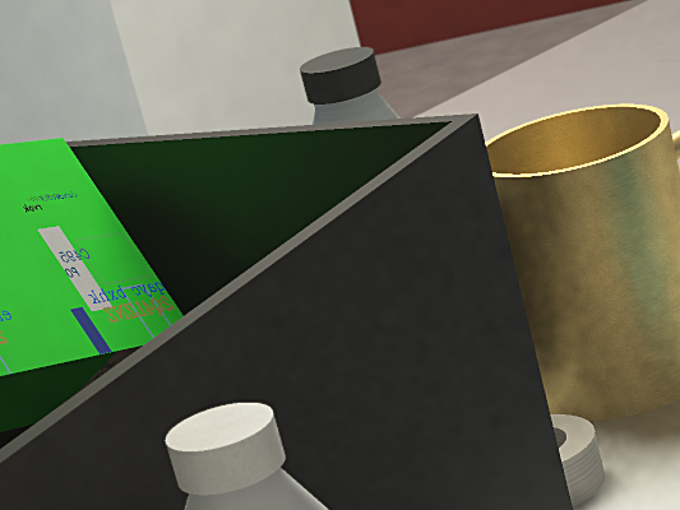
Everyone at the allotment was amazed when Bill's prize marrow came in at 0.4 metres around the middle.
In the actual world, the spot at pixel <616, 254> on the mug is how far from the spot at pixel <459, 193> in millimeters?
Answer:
About 166 mm.
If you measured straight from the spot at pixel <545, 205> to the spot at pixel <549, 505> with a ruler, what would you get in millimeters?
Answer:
About 149 mm.
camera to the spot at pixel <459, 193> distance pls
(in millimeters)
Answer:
About 883 mm.
